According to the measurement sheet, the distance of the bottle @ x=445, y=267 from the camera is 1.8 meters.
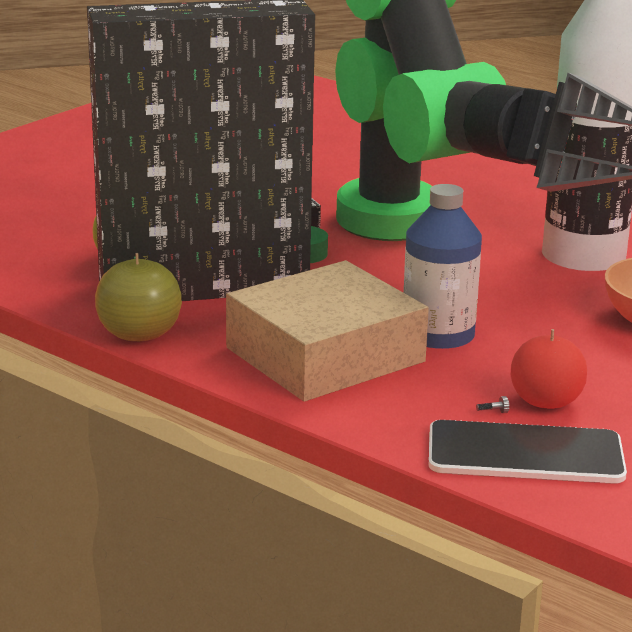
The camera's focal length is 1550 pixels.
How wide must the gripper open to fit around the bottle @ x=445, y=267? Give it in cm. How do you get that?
Depth = 180.0 cm (from the question)
Edge pixels: (405, 263), (479, 268)
Span in the image = √((479 − 405)² + (268 − 263)²) = 74 px
Physical span = depth × span in the image / focal length = 180.0 × 74 / 1550 = 8.6 cm
